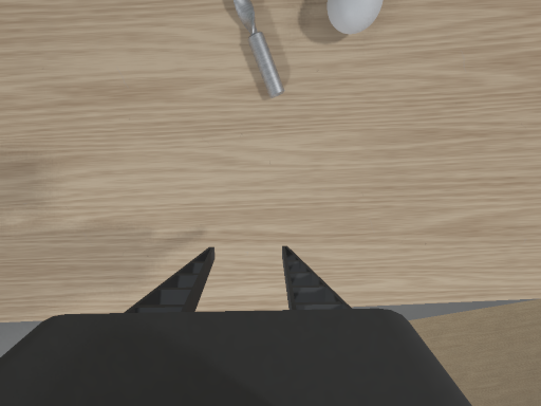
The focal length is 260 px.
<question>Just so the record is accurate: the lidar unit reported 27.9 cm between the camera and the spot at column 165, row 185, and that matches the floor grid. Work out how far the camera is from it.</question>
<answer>27.9 cm.</answer>
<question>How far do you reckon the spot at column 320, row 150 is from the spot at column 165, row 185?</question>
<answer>16.8 cm.</answer>
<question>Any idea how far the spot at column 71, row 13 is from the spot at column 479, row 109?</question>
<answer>39.1 cm.</answer>
